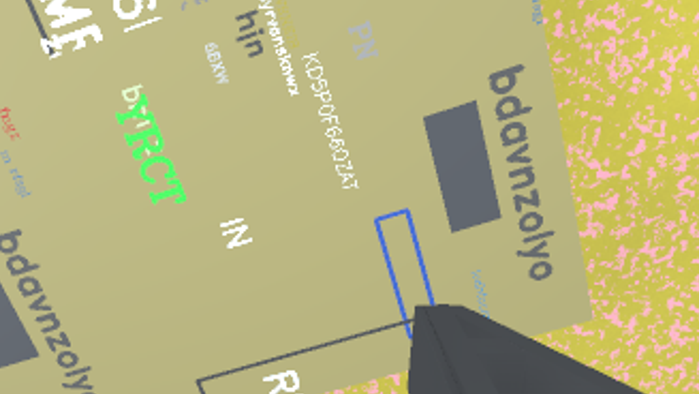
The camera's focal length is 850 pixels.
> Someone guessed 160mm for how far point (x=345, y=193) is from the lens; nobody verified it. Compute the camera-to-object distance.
~158mm
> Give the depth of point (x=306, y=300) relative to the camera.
~166mm
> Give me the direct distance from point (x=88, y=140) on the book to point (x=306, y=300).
~52mm
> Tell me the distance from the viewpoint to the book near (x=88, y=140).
~147mm
